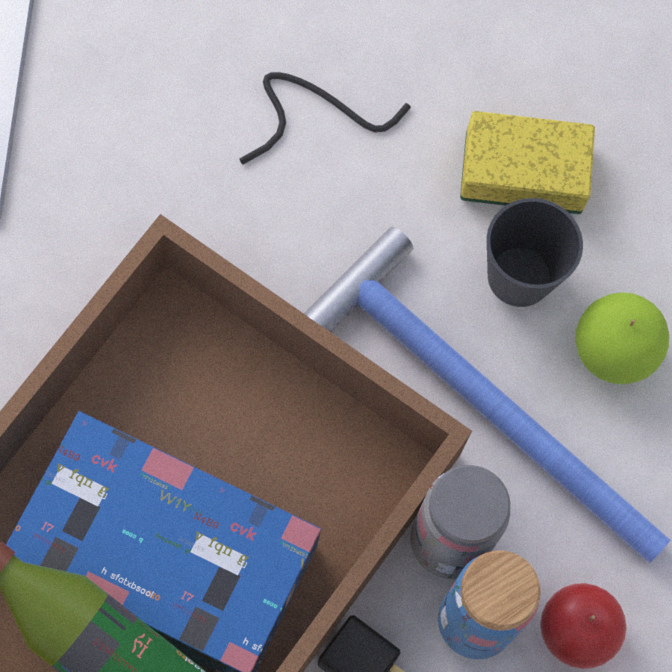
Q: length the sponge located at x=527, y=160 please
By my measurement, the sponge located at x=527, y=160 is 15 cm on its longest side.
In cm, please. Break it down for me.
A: Physical size ≈ 15.0 cm, as given
Answer: 15.0 cm
